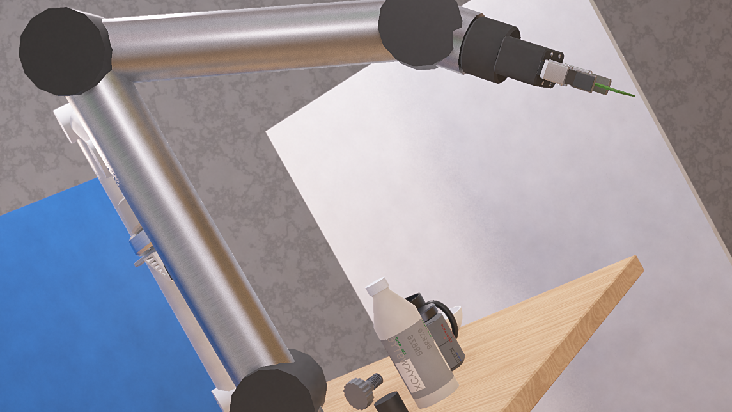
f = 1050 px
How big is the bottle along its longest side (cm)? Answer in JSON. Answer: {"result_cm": 18}
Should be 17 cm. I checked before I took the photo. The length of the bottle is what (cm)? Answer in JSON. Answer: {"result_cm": 17}
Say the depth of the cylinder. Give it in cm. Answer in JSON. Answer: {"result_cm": 133}
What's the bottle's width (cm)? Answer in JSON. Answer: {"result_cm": 6}
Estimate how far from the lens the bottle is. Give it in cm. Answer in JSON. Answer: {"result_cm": 131}
